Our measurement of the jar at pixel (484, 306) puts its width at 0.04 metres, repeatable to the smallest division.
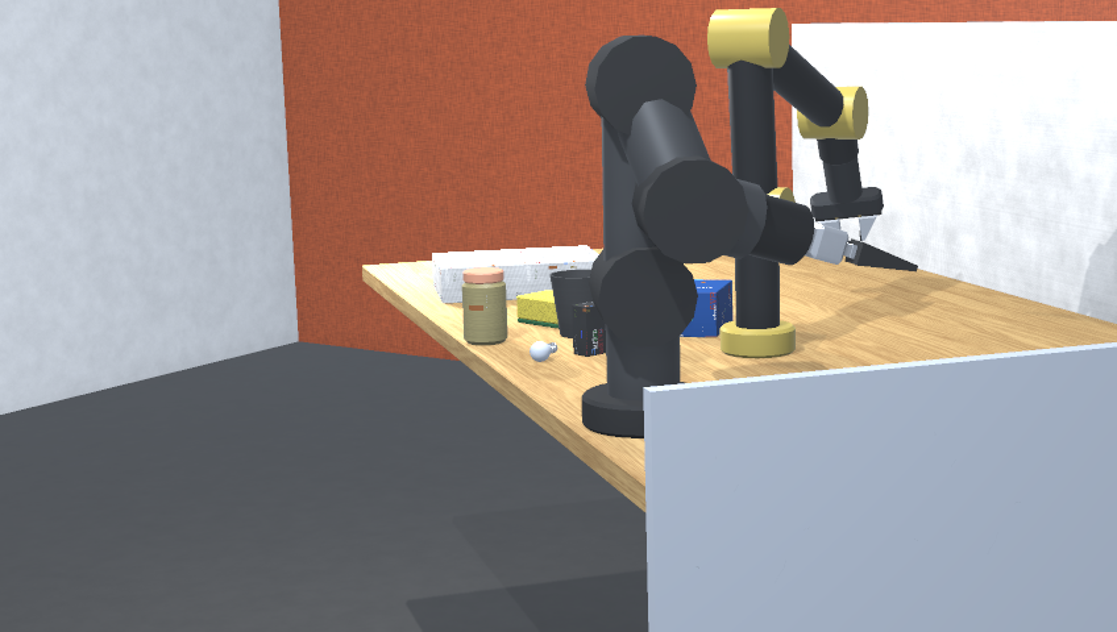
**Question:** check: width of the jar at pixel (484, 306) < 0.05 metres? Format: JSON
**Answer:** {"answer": true}

